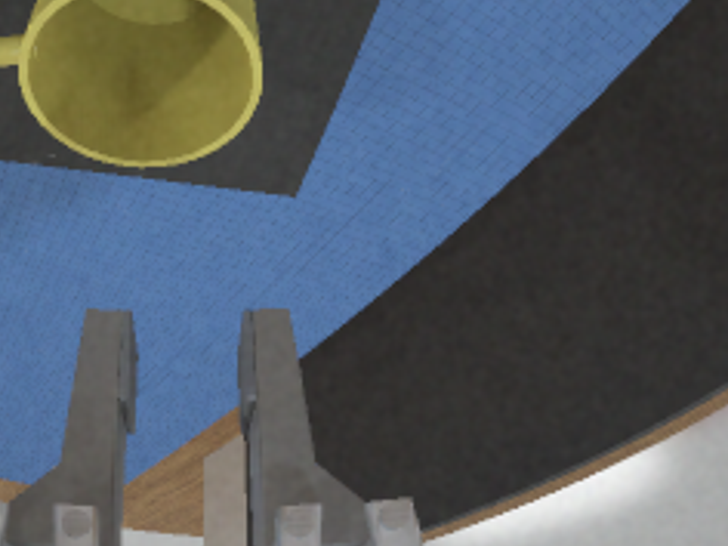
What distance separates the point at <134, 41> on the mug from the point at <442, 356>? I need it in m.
Somewhere around 0.582 meters.
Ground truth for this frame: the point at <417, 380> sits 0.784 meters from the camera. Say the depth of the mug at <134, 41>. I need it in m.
Depth: 0.246 meters.
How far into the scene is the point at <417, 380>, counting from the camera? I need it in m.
I'll go with the given 0.784 meters.
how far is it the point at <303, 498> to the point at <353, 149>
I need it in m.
0.273 meters
